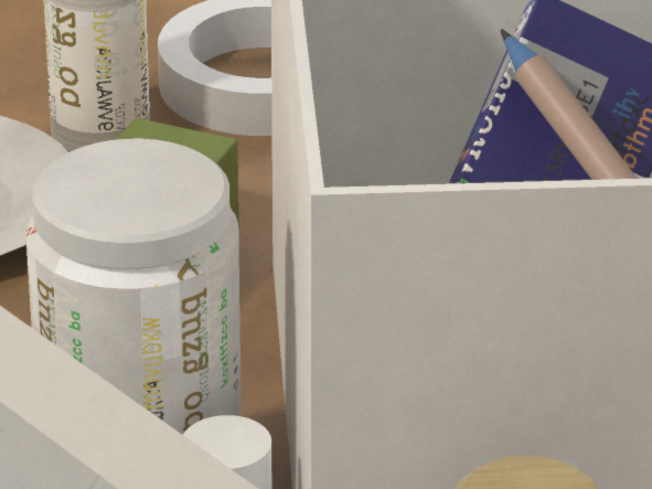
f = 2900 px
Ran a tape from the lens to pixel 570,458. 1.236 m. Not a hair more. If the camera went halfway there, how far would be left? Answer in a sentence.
That would be 0.618 m.
